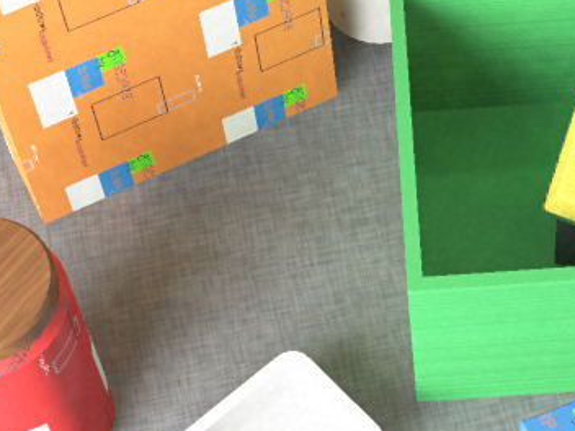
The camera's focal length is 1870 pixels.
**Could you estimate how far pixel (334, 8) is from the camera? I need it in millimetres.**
About 1145 mm.

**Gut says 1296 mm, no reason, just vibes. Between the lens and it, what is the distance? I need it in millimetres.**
Pixel (334, 8) sits about 1145 mm away.

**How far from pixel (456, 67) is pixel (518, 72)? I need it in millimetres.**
The distance is about 37 mm.

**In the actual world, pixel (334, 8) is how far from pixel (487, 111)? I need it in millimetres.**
It's about 115 mm.

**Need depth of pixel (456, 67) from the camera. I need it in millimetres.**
Its depth is about 1085 mm.

